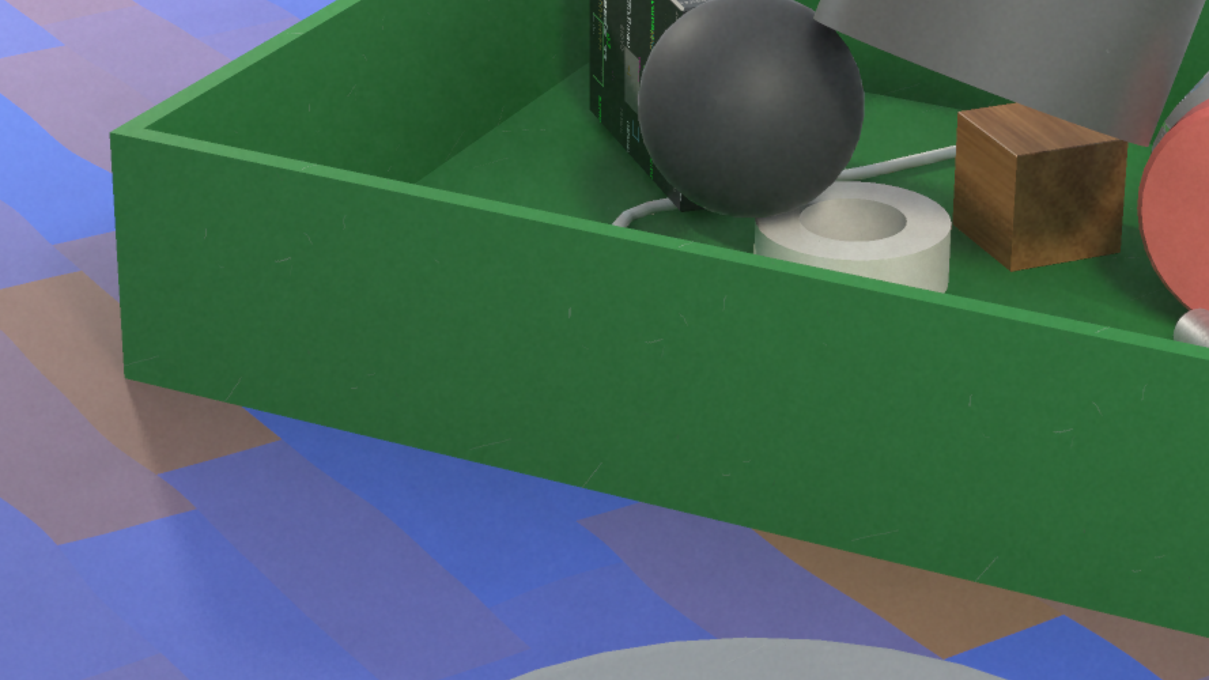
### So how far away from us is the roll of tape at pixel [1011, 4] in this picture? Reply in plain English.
Relative to the camera, the roll of tape at pixel [1011, 4] sits at a depth of 90.5 cm.

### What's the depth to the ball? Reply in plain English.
Measured from the camera, the ball is 94.8 cm away.

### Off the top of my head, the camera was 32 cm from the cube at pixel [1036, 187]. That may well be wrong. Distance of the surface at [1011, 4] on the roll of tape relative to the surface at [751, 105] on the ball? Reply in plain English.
Measured in 3D, the distance from the surface at [751, 105] on the ball to the surface at [1011, 4] on the roll of tape is 8.7 cm.

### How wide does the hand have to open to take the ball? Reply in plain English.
The ball has a width of 6.5 cm.

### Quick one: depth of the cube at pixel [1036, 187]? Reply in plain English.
The cube at pixel [1036, 187] sits 100.3 cm from the camera.

